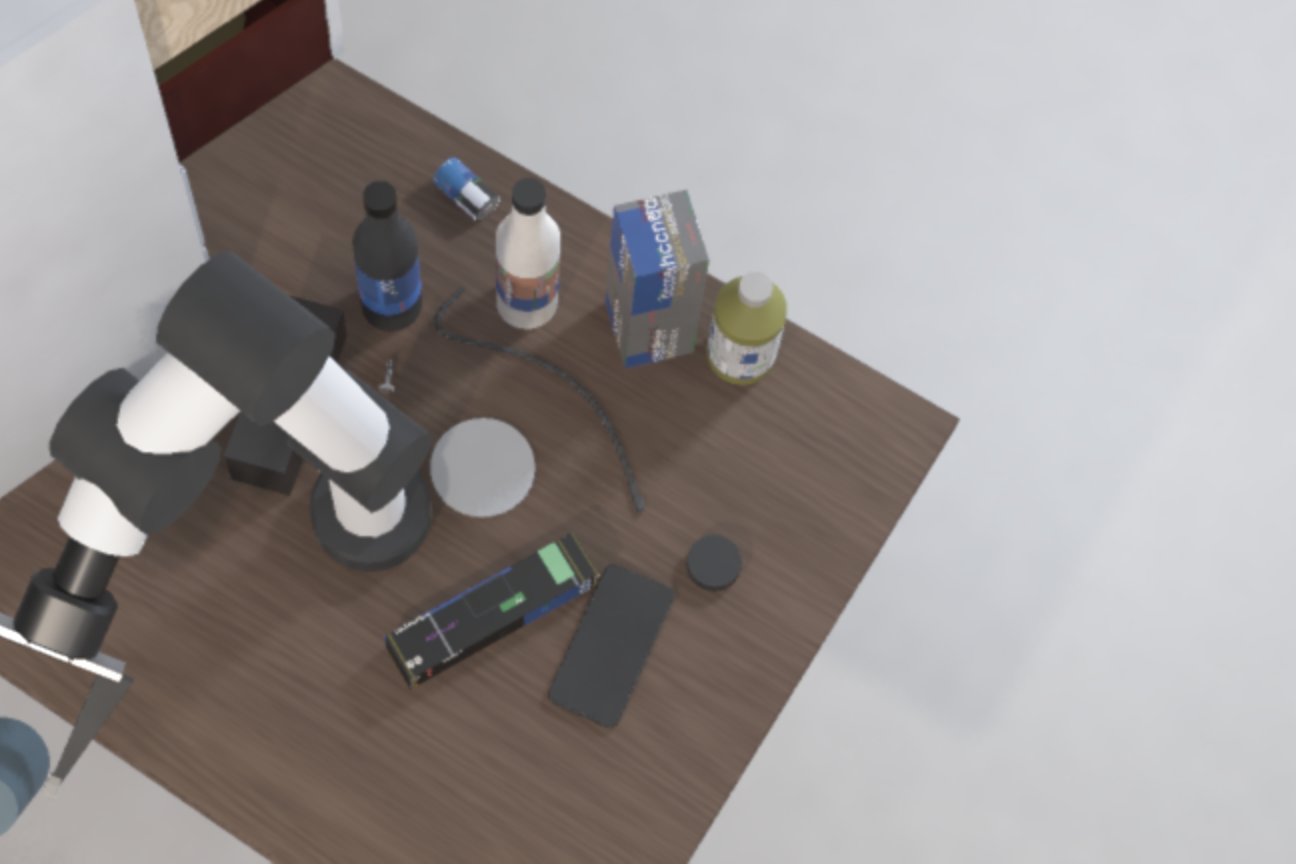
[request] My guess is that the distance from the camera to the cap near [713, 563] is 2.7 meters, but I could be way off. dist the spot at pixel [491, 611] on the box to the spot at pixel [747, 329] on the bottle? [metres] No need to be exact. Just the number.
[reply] 0.3
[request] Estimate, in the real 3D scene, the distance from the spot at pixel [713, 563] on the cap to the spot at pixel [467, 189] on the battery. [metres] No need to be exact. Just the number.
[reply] 0.4
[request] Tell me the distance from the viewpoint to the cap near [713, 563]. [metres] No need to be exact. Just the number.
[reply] 2.1
